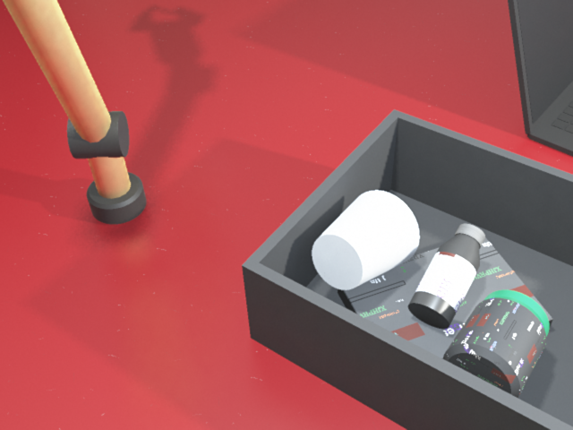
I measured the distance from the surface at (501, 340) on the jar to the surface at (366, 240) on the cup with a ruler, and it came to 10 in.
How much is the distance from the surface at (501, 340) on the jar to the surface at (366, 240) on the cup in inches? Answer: 10 in
